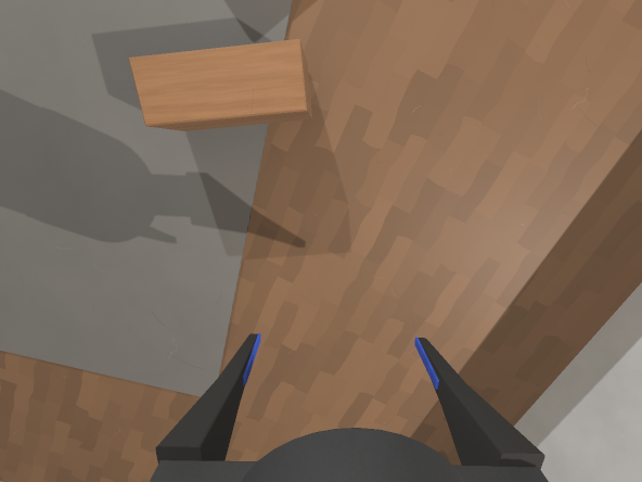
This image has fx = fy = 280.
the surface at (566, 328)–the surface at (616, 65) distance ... 188mm
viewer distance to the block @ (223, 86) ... 140mm
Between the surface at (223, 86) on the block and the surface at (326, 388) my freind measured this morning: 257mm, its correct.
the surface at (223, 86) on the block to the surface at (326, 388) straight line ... 257mm
